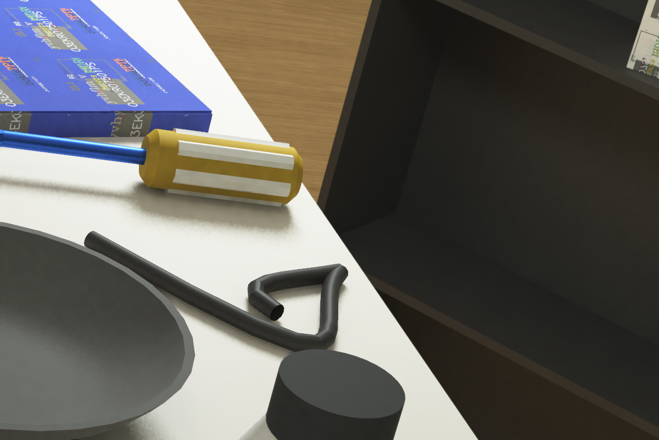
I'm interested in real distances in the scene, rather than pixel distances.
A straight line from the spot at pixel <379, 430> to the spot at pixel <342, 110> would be 150 cm long.
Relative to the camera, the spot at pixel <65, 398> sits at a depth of 59.9 cm.
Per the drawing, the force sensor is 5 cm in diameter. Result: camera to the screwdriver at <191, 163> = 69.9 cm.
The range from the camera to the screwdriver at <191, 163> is 69.9 cm.
